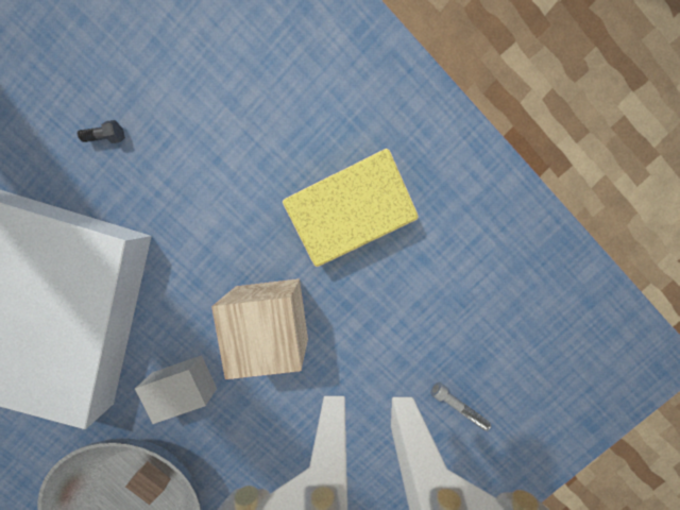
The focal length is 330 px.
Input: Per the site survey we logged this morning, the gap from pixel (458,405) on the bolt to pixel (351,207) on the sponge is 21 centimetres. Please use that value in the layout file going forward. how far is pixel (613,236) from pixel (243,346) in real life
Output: Approximately 141.4 centimetres
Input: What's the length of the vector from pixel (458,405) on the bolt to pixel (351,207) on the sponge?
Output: 21 centimetres
